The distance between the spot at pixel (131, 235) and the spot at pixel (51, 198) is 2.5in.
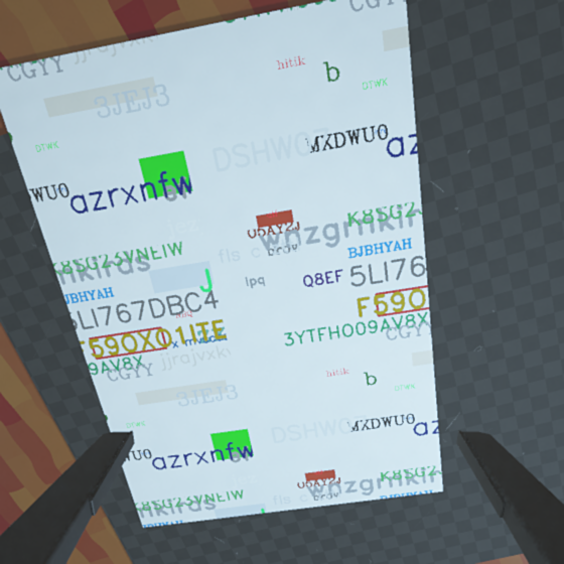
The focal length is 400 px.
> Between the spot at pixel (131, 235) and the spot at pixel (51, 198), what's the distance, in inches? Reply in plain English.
Straight-line distance, the spot at pixel (131, 235) to the spot at pixel (51, 198): 2.5in.
